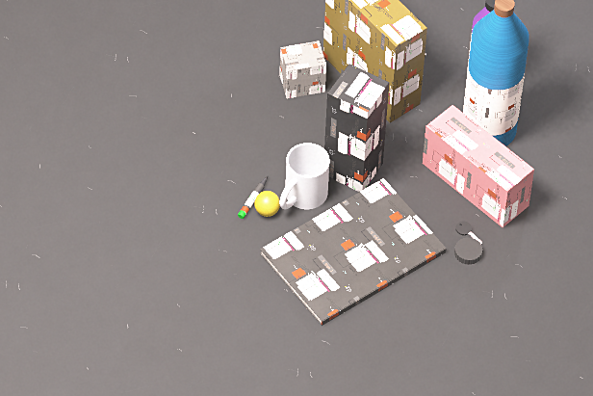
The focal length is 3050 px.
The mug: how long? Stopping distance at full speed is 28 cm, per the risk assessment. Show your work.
Distance from the camera: about 473.2 cm
Endpoints: (303, 208), (307, 143)
Span in the image = sqrt((307 - 303)^2 + (208 - 143)^2) = 65 px
Actual span = distance from the camera * span in the image / focal length = 473.2 * 65 / 3050 = 10.1 cm
